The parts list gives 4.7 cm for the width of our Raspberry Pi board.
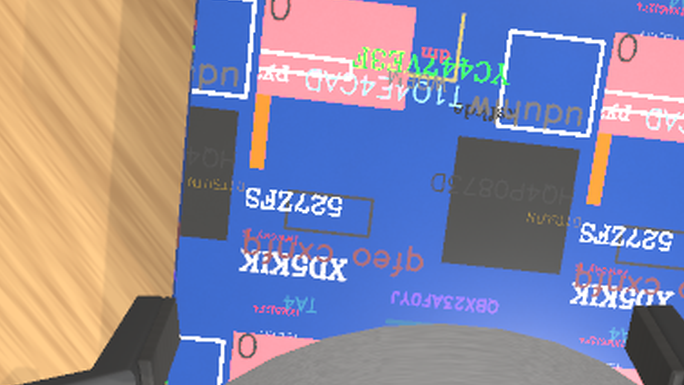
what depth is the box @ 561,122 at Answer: 18.9 cm
